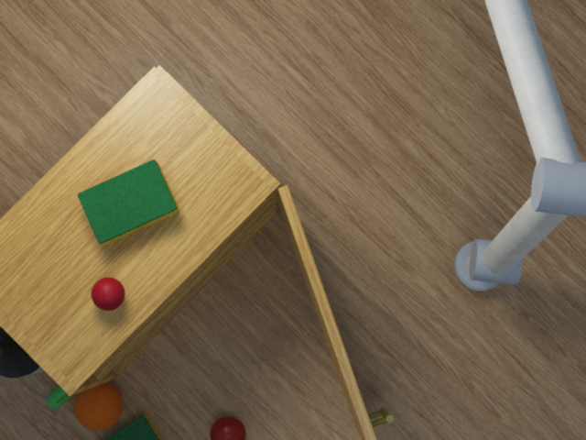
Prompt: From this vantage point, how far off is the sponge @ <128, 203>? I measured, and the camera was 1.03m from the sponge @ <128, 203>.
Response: 1.03m

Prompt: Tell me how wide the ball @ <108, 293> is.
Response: 0.03m

